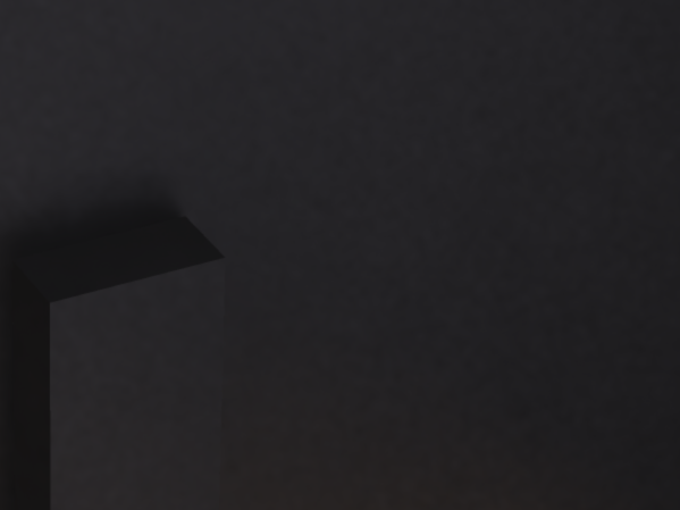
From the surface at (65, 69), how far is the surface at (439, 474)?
approximately 22.1 cm

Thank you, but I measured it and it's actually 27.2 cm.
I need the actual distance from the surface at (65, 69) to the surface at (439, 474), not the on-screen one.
27.2 cm

